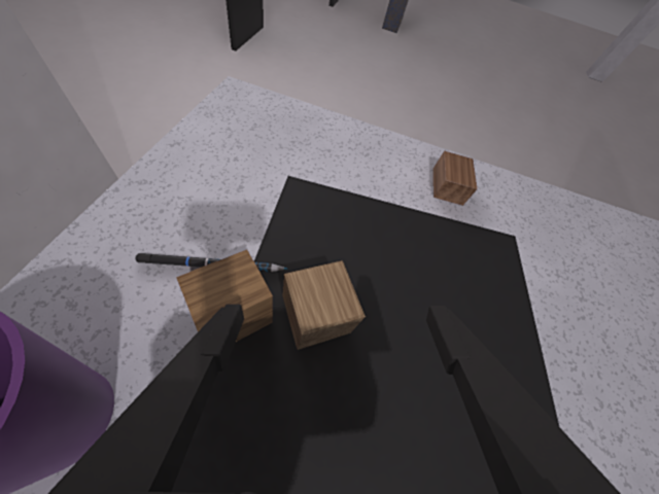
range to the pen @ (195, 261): 202 mm
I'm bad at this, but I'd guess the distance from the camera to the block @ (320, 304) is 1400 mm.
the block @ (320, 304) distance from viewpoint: 166 mm
